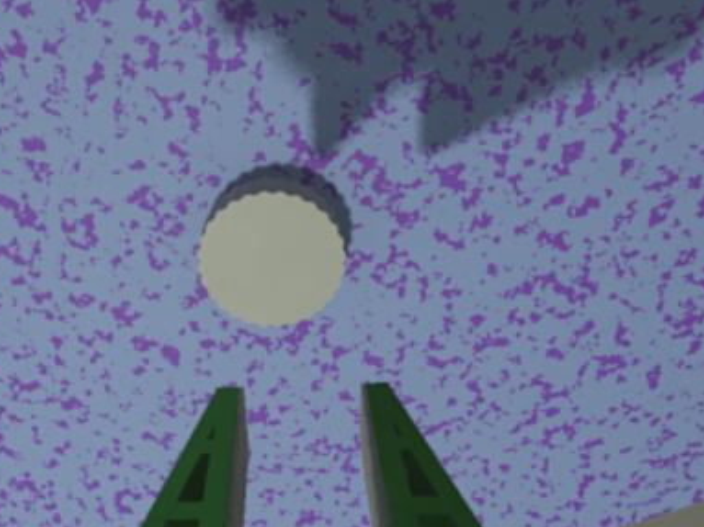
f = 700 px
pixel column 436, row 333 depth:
9.6 inches.
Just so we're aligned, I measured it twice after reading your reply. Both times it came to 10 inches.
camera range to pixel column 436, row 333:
10 inches.
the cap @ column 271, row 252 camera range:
8.6 inches.
